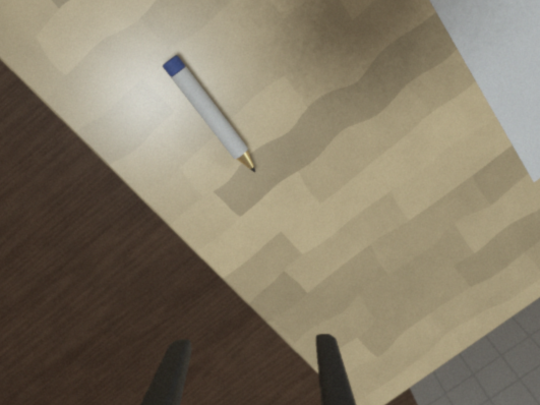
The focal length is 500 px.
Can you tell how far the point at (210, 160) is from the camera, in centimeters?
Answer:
37.4 centimeters
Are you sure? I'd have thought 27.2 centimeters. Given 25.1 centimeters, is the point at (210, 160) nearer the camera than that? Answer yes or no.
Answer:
No
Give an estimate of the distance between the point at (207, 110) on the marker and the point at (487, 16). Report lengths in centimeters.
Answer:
21.2 centimeters
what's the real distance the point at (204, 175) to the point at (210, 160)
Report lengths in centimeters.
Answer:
1.3 centimeters
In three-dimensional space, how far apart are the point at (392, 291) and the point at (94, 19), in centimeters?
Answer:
31.3 centimeters
